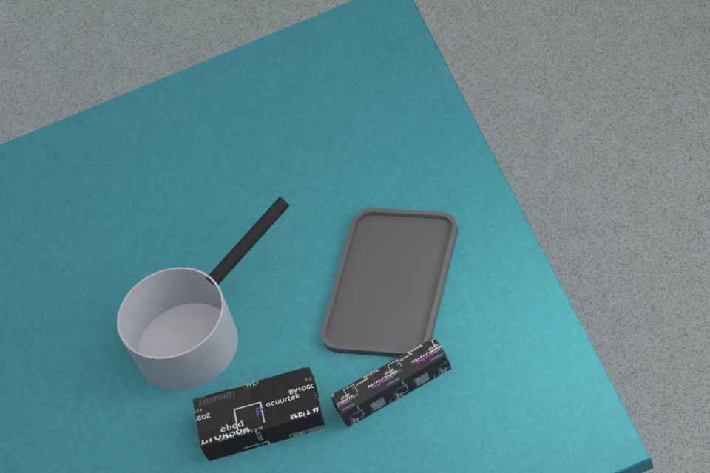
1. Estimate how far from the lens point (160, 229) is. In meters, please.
3.57 m
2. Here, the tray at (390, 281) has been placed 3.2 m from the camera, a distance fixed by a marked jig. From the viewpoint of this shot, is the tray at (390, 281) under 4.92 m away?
yes
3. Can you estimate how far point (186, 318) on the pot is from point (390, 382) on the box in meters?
0.36 m
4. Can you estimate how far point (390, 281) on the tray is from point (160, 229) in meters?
0.39 m
